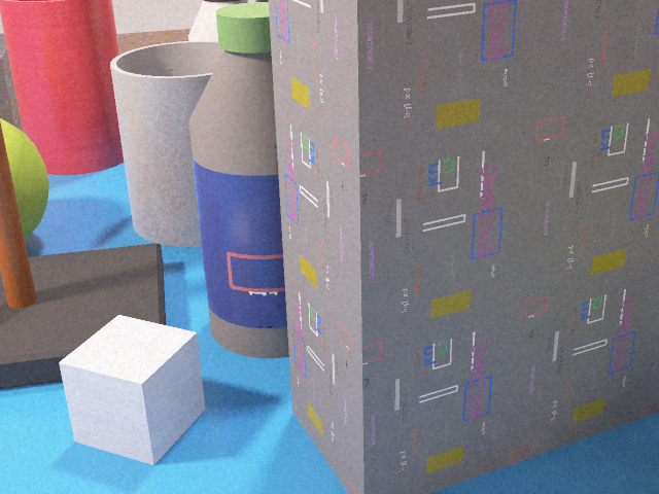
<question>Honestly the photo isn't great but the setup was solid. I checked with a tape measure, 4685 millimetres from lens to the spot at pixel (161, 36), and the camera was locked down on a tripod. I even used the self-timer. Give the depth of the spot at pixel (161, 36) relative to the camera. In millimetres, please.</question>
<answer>4685 millimetres</answer>
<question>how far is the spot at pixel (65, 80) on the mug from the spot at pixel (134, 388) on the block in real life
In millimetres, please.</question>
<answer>~305 millimetres</answer>
